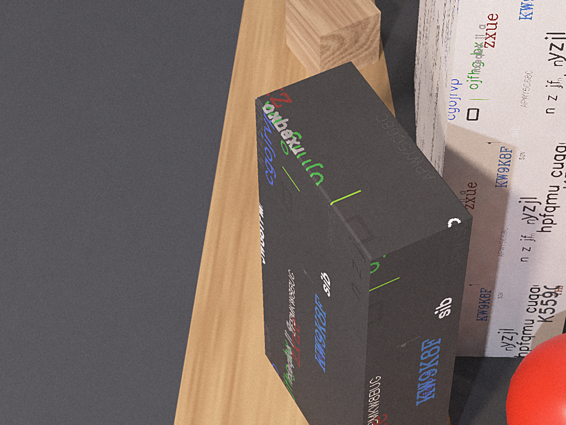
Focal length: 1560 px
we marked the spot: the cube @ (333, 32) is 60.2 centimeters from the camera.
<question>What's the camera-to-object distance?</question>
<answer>60.2 centimeters</answer>
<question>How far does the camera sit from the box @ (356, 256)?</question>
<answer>41.2 centimeters</answer>
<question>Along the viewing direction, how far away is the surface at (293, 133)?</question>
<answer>43.1 centimeters</answer>
